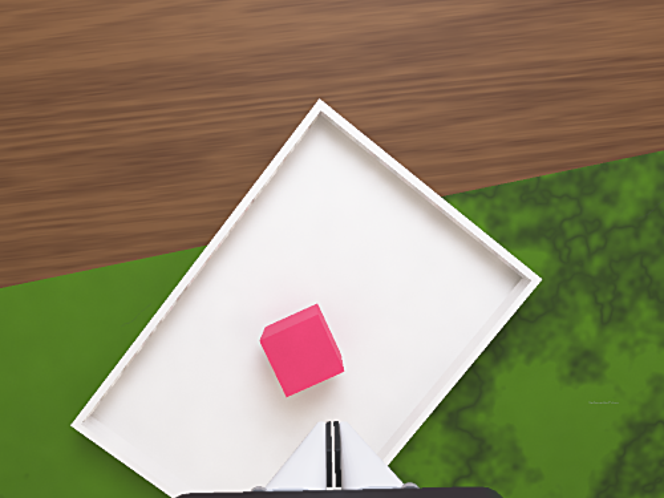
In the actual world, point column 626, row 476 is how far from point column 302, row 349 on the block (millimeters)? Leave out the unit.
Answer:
211
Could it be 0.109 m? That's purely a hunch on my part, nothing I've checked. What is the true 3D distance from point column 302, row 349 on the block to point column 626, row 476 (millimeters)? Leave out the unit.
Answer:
211
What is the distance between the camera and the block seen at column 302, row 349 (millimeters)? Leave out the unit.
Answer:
261
